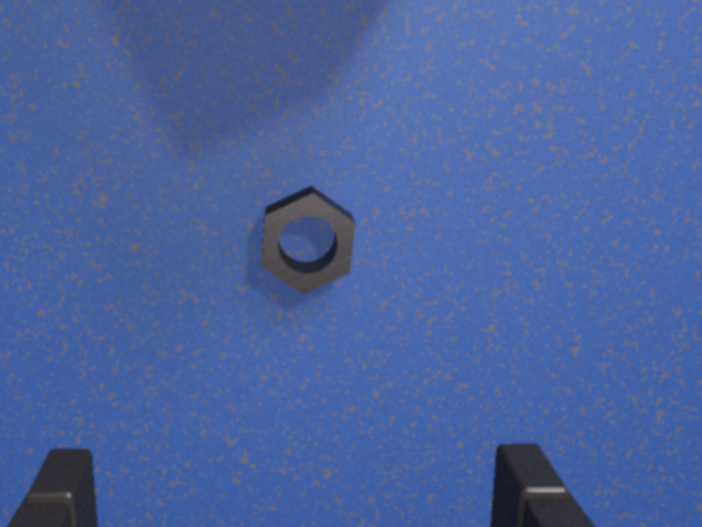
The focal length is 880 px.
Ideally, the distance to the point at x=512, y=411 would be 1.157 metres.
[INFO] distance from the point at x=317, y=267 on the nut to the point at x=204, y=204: 0.038 metres
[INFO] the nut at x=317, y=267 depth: 0.256 metres
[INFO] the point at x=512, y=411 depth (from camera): 0.283 metres
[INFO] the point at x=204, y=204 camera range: 0.258 metres
